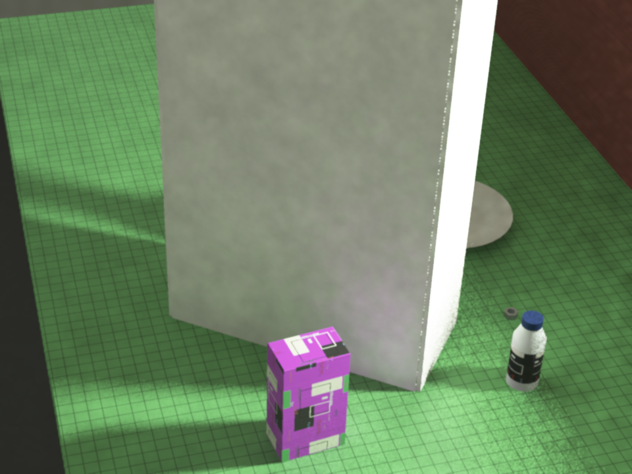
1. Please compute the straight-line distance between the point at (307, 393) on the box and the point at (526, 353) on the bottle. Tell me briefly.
Looks like 34cm.
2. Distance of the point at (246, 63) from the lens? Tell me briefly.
Somewhere near 161cm.
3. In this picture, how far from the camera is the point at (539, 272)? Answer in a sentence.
I'd estimate 205cm.
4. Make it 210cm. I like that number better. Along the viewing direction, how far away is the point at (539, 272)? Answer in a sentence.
It's 205cm away.
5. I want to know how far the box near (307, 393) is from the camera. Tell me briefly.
Estimated at 164cm.
